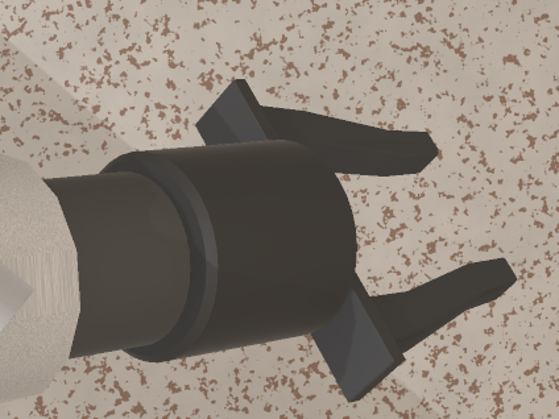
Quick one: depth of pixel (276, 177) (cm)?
53.1 centimeters
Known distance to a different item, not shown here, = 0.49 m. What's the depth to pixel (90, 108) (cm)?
153 centimeters
